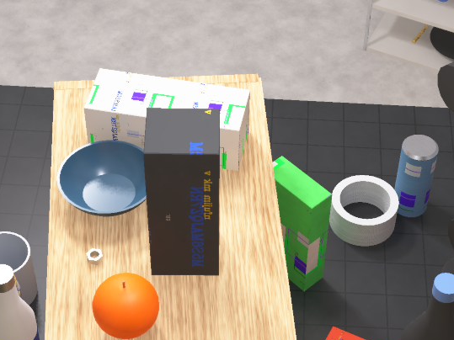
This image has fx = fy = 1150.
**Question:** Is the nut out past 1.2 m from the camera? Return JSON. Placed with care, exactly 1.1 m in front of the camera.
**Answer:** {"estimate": false}

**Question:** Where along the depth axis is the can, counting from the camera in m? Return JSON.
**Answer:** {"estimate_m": 1.4}

